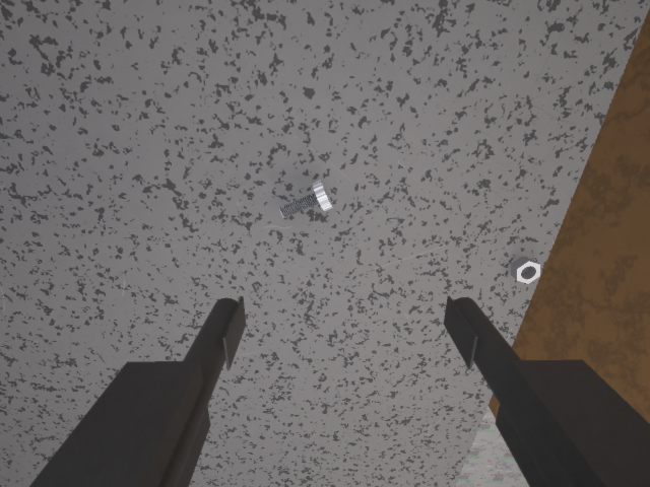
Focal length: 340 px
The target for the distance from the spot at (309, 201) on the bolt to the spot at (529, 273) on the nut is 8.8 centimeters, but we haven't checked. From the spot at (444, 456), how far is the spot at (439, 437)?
roughly 2.7 centimeters
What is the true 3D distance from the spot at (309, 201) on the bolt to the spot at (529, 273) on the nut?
roughly 16.7 centimeters
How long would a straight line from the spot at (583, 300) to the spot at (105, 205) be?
roughly 73 centimeters
